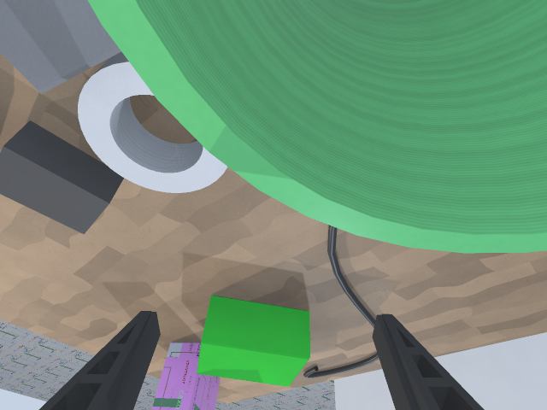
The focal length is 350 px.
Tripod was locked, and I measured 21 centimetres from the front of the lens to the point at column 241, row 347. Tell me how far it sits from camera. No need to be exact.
21 centimetres
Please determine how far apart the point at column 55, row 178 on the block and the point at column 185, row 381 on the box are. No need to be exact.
19 centimetres
